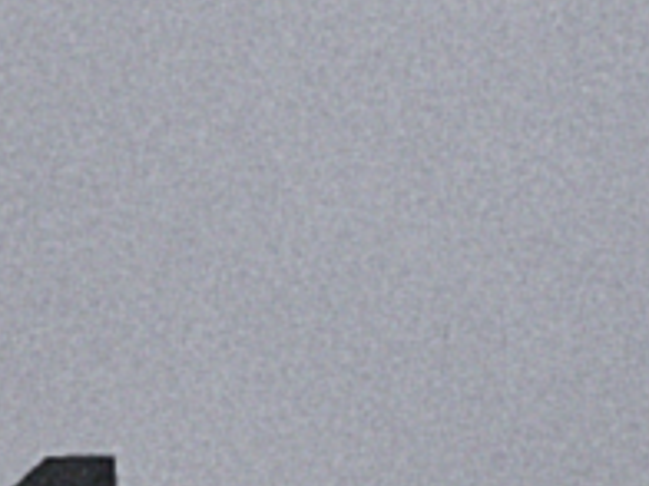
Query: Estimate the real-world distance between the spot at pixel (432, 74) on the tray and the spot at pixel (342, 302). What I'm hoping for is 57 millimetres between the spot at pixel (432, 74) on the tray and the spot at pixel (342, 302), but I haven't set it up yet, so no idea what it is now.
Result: 41 millimetres.
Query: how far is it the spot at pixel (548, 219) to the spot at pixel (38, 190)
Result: 80 millimetres.
